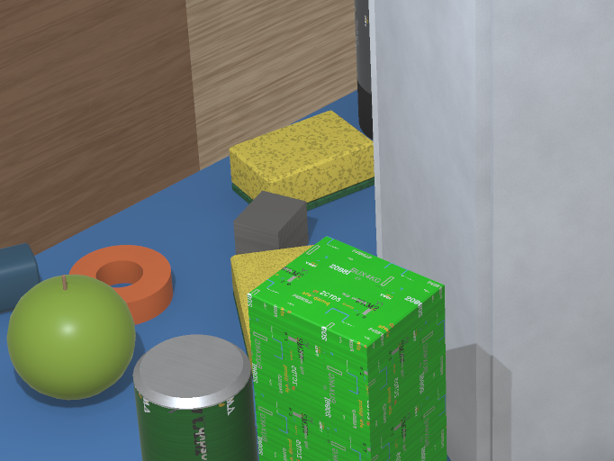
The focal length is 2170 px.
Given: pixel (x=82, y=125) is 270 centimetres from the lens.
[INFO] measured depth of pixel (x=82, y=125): 270 centimetres
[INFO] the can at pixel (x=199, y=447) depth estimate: 122.2 centimetres
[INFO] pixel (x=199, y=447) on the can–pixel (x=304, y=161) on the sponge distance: 39.1 centimetres
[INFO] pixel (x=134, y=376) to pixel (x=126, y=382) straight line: 19.5 centimetres
